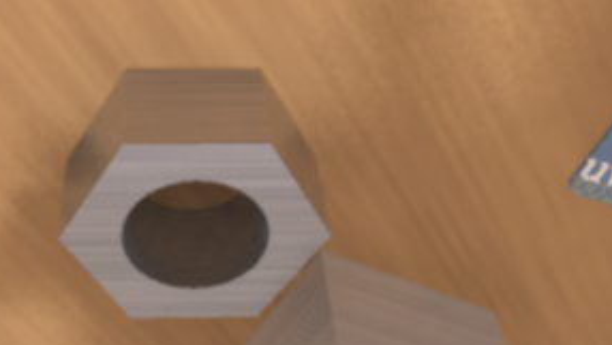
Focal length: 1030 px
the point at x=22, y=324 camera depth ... 205 millimetres.
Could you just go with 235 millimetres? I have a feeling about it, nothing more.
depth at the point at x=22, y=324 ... 205 millimetres.
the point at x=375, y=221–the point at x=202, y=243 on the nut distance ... 35 millimetres.
